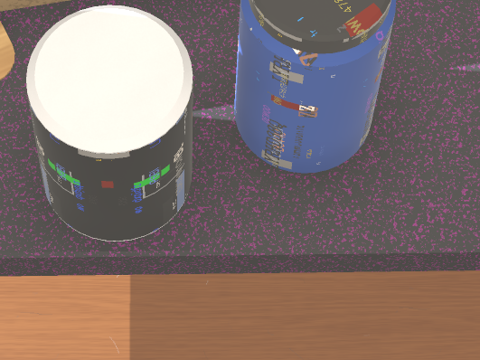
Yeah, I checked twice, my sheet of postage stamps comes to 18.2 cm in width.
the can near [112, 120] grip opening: 7.2 cm
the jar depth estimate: 74.2 cm
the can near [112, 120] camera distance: 74.9 cm
